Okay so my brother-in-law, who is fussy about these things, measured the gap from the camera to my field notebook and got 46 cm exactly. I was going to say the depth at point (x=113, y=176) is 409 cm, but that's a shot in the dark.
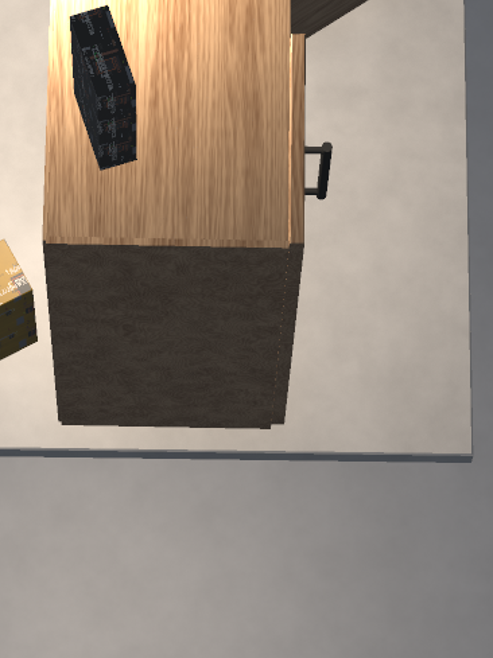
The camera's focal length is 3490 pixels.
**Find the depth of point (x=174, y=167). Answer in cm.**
~327 cm

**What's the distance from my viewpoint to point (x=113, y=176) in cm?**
~327 cm

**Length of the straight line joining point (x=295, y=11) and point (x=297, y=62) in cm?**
~53 cm

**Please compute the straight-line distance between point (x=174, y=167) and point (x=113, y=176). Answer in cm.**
~6 cm

